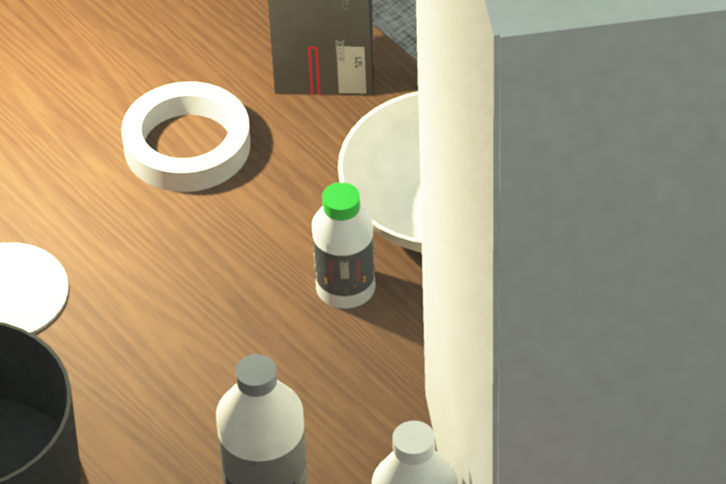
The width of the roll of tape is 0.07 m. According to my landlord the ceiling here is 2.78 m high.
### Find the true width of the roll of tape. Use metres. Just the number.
0.07

